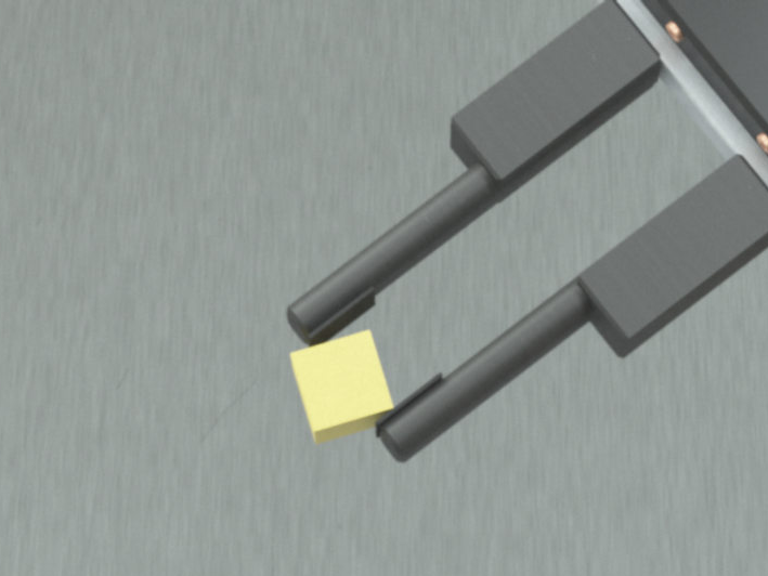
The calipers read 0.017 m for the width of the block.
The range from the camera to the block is 0.83 m.
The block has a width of 0.017 m.
